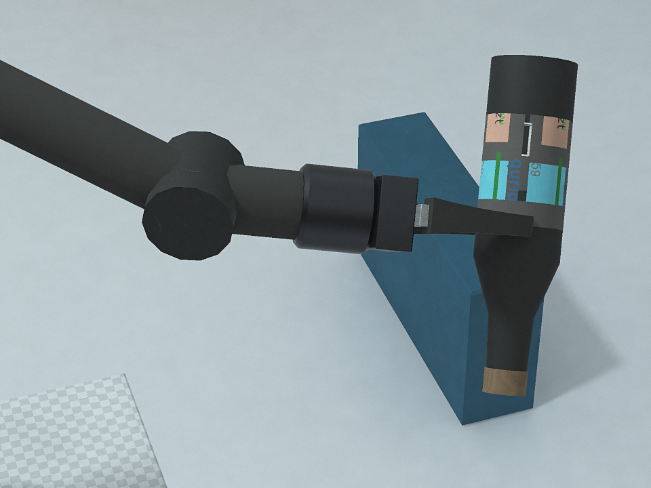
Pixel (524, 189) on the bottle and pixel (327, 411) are 57 inches apart.
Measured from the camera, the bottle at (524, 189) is 44 inches away.
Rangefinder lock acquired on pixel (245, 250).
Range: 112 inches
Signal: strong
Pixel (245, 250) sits 112 inches from the camera.
